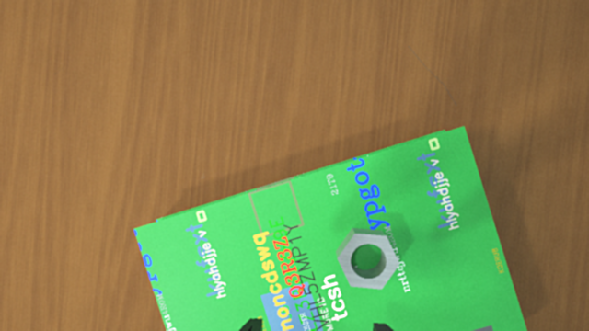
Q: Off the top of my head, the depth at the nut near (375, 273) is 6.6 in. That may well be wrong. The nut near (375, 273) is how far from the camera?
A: around 7.3 in
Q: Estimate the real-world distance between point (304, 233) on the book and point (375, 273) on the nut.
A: around 1.6 in
